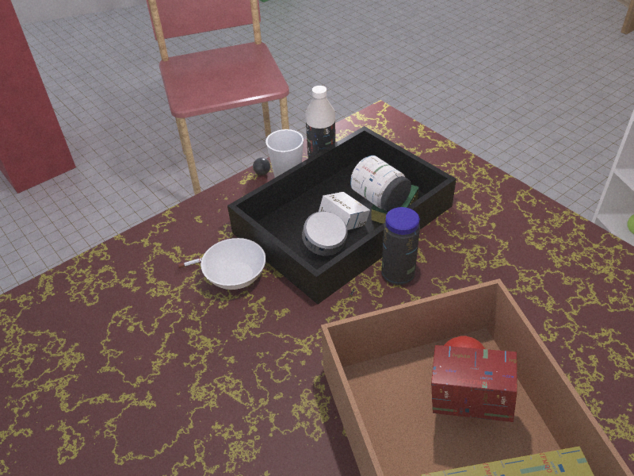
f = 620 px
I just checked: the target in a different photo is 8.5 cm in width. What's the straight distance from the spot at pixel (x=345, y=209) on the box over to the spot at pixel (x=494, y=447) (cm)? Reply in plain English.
A string stretched from the spot at pixel (x=345, y=209) on the box to the spot at pixel (x=494, y=447) would measure 51.9 cm.
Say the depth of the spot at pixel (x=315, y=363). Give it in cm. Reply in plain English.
Relative to the camera, the spot at pixel (x=315, y=363) sits at a depth of 103.7 cm.
